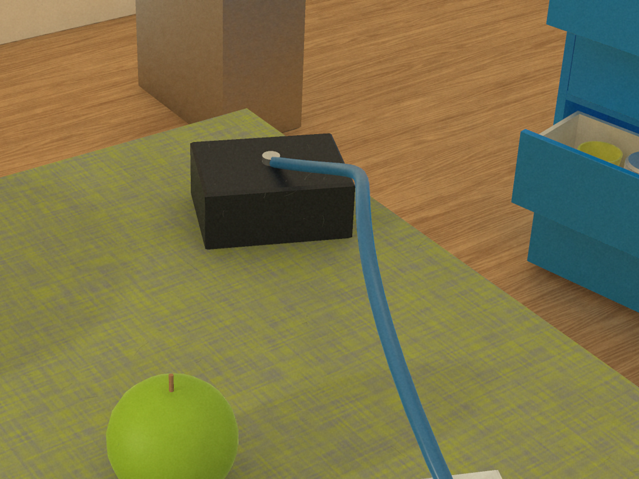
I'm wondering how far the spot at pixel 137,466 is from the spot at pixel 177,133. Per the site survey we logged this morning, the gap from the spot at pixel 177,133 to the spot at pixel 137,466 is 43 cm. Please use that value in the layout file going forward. That's given as 43 cm.
